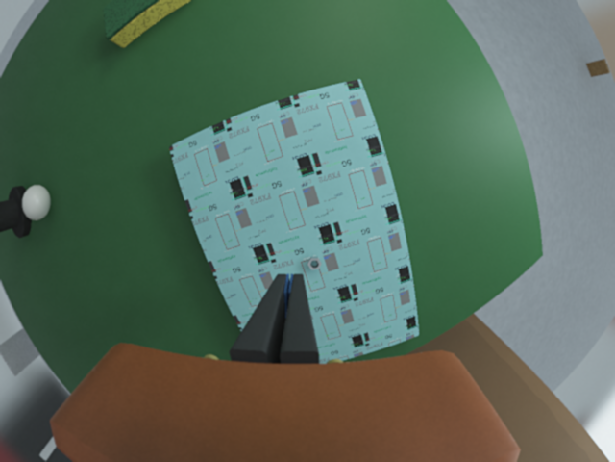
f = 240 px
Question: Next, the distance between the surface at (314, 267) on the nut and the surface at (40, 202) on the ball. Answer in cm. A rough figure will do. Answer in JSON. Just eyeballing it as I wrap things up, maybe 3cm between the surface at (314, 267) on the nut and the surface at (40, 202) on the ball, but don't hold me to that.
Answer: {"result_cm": 36}

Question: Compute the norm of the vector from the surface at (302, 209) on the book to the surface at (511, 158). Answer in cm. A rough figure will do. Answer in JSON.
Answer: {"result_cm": 24}

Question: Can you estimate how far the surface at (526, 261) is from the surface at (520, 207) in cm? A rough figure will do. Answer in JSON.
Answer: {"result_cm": 8}

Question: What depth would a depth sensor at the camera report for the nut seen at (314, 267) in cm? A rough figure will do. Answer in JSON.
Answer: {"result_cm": 19}

